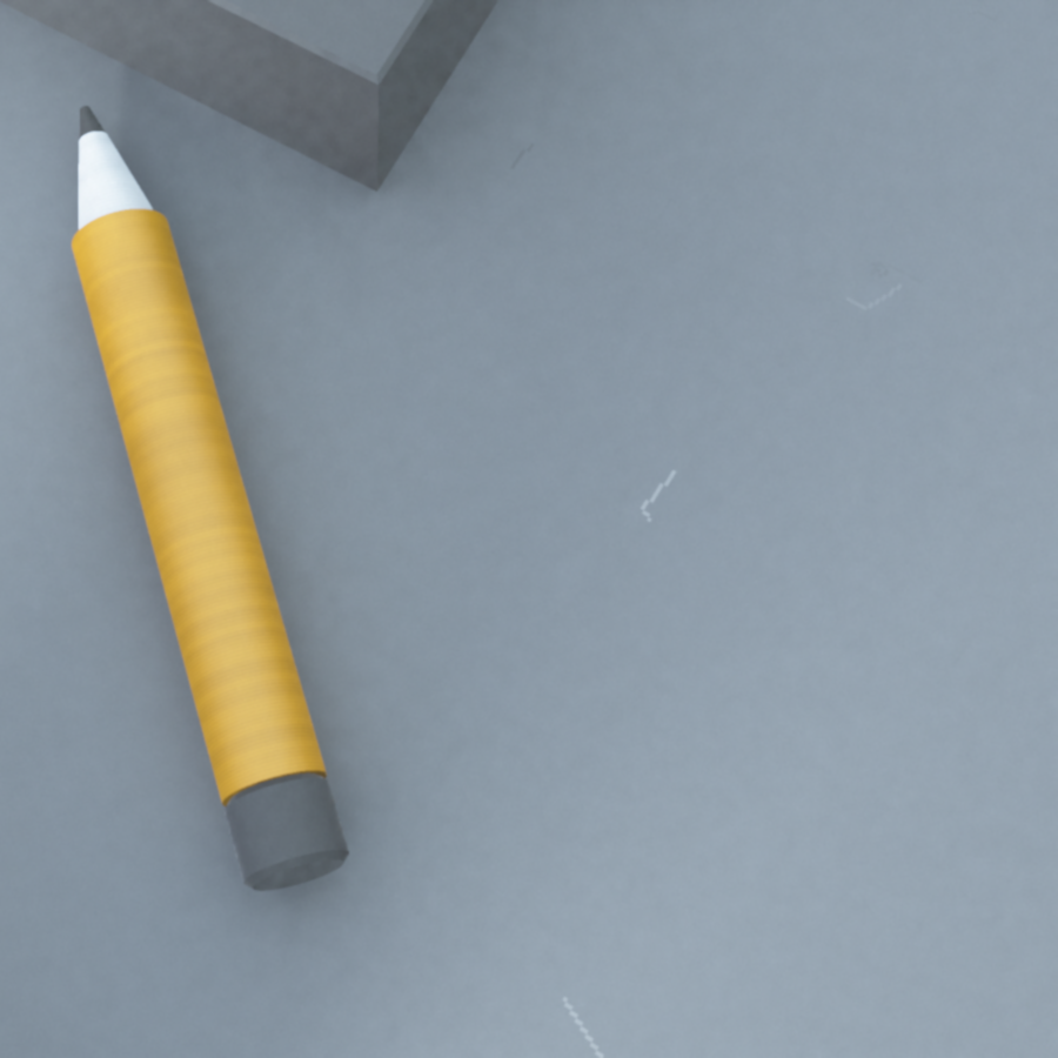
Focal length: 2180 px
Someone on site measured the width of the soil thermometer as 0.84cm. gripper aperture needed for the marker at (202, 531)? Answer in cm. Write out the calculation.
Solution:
Distance from the camera ≈ 29.4 cm
Opposite edges: (142, 509), (241, 481)
Apparent size = sqrt((241 - 142)^2 + (509 - 481)^2) = 103 px
Physical size = distance from the camera * apparent size / focal length = 29.4 * 103 / 2180 = 1.4 cm
